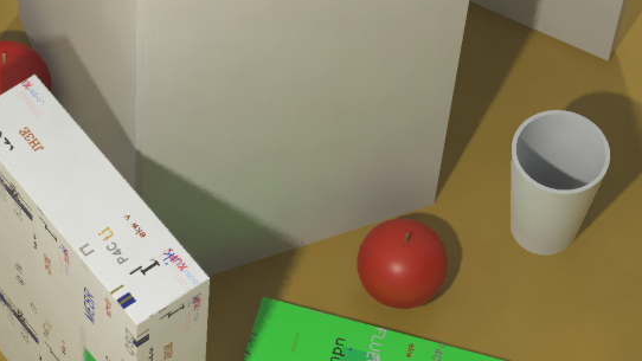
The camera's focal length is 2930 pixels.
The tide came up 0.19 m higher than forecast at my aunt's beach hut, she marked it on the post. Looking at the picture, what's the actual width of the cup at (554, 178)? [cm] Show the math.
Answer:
Distance ≈ 198.2 cm
Opposite edges: (510, 181), (599, 184)
Span in the image = √((599 − 510)² + (184 − 181)²) = 89 px
Actual span = distance × span in the image / focal length = 198.2 × 89 / 2930 = 6.0 cm
